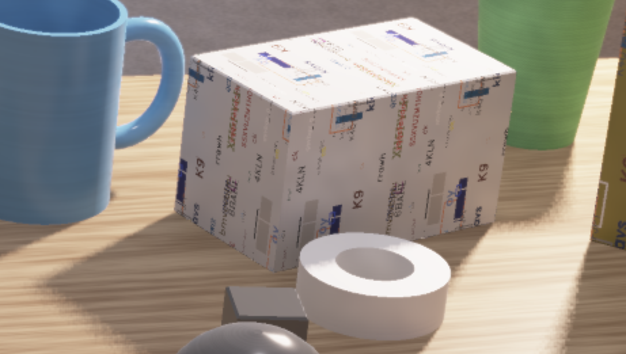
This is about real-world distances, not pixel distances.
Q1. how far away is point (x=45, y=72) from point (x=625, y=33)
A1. 0.24 meters

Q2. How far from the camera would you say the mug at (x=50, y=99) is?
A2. 1.3 meters

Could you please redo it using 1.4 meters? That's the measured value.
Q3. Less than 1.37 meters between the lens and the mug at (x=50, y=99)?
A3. no

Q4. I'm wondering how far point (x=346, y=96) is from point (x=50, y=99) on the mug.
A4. 0.13 meters

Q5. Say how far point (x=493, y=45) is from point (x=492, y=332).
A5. 0.23 meters

